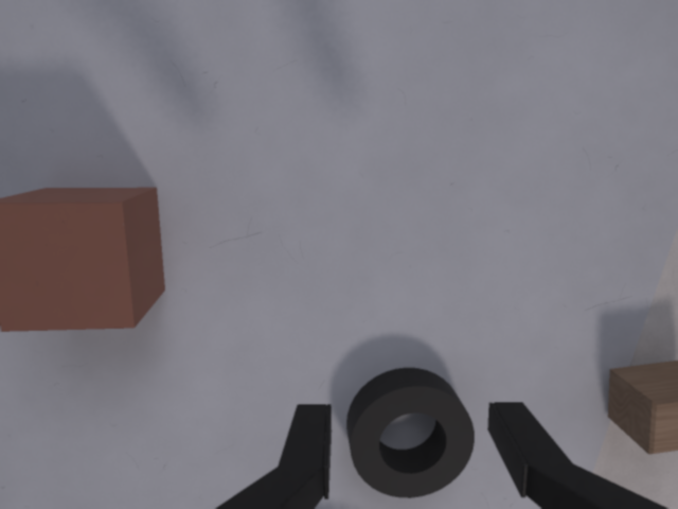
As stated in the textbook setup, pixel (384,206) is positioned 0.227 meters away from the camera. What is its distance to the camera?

0.227 meters

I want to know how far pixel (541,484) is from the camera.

0.118 meters

